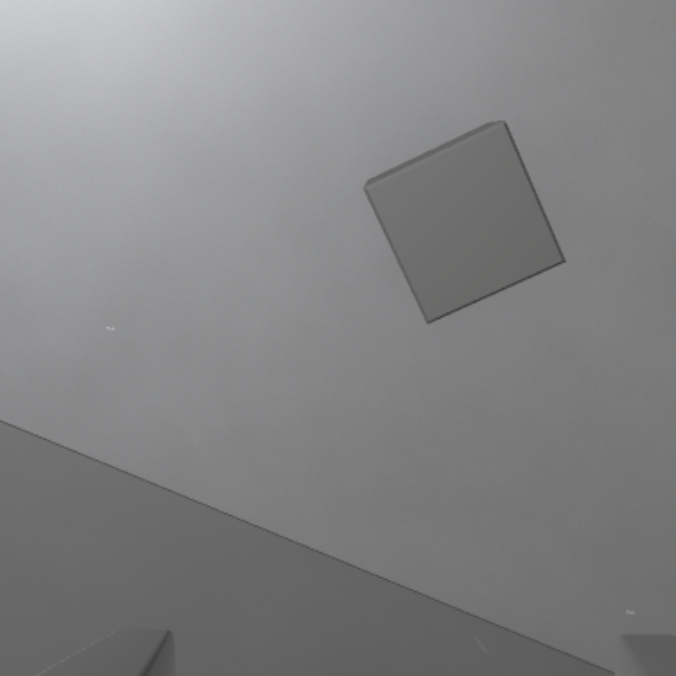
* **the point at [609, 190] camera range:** 7.9 inches
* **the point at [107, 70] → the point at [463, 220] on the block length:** 3.8 inches
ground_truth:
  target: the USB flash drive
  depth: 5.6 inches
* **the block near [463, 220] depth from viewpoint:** 6.8 inches
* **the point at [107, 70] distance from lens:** 8 inches
